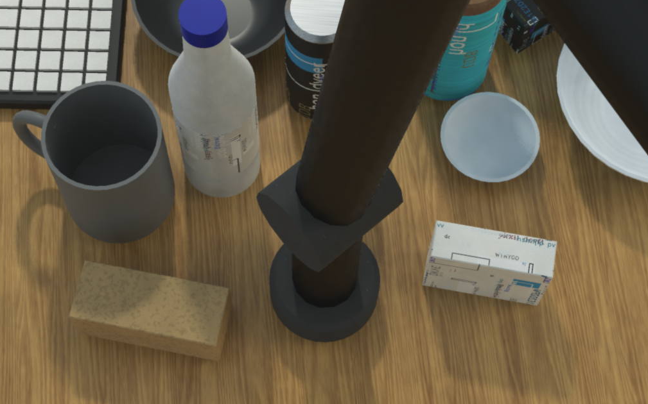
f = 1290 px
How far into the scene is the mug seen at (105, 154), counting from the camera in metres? 1.012
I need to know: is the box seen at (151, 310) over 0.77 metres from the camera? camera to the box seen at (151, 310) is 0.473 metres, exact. no
